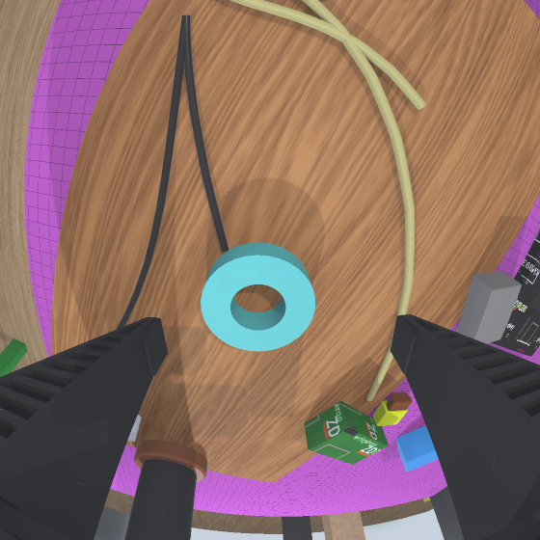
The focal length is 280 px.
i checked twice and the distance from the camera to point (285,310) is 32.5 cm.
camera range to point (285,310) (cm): 32.5
